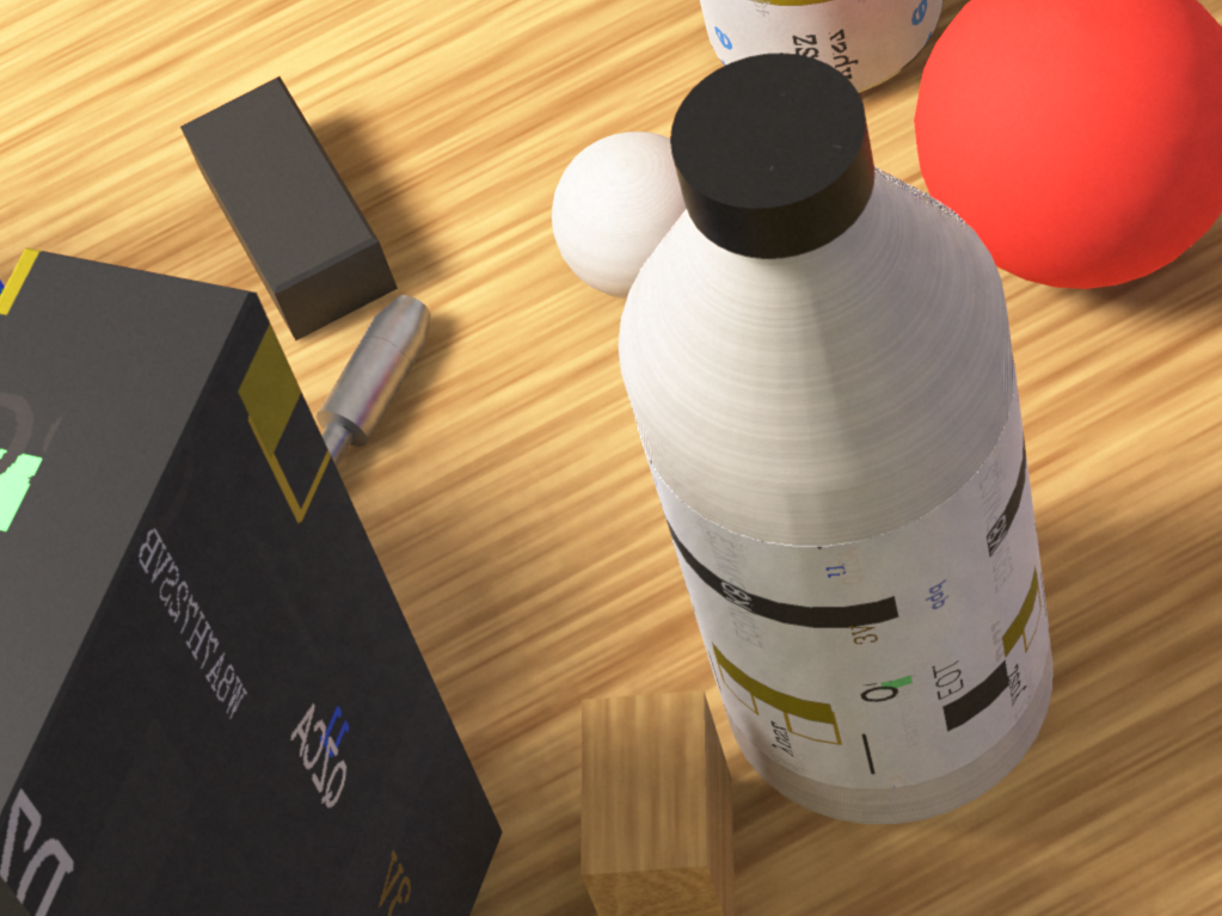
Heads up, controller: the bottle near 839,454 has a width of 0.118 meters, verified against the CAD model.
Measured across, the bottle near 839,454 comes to 0.118 meters.
